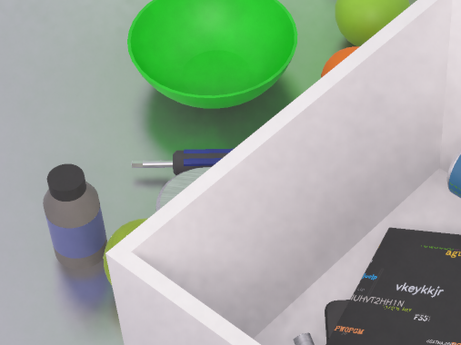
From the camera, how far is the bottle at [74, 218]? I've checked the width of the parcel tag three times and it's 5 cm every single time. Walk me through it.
Real size ≈ 4.3 cm
Edges: (47, 222), (100, 210)
Apparent size = √((100 − 47)² + (222 − 210)²) = 54 px
Focal length ≈ 1460 px
Distance from the camera = focal length × real size ÷ apparent size = 1460 × 4.3 ÷ 54 = 116.3 cm
